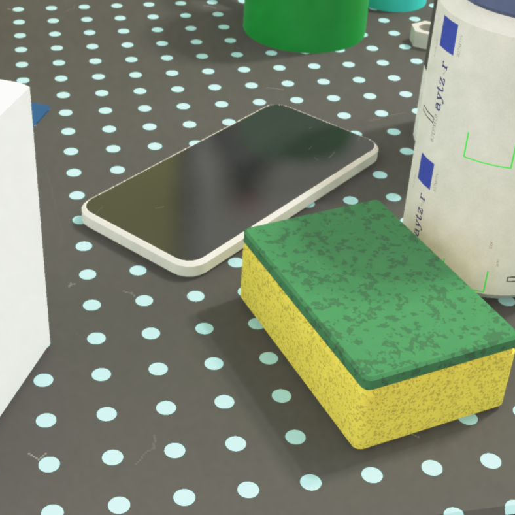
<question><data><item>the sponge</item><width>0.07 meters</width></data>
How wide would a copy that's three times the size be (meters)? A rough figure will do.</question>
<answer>0.21 meters</answer>
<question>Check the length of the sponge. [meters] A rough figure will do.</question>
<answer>About 0.1 meters</answer>
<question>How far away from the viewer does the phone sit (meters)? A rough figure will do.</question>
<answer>About 0.49 meters</answer>
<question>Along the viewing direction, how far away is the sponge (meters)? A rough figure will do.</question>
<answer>About 0.36 meters</answer>
